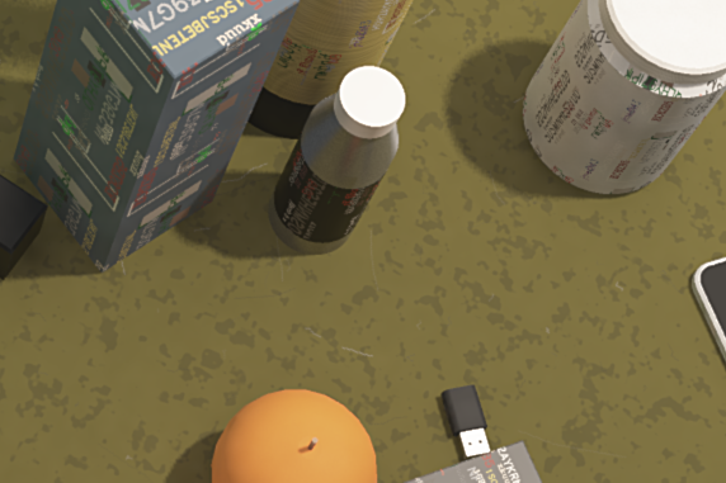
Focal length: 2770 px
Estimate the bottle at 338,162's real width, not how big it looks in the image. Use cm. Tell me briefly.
Approximately 4cm.
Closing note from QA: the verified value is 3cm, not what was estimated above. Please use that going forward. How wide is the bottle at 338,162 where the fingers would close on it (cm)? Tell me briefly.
3cm wide.
